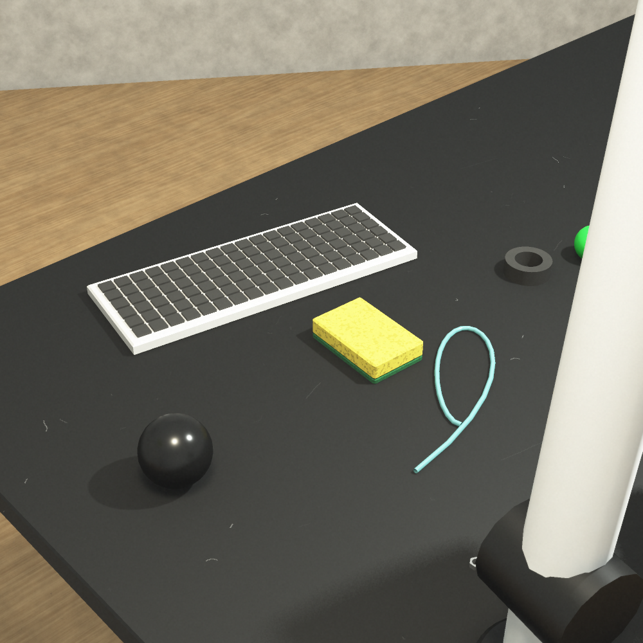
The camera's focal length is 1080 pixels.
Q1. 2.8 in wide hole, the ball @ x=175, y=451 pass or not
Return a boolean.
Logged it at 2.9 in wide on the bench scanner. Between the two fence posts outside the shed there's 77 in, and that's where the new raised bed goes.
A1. false

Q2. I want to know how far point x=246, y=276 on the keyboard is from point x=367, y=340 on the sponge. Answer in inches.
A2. 8.2

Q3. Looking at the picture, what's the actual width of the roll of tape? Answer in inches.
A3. 2.4

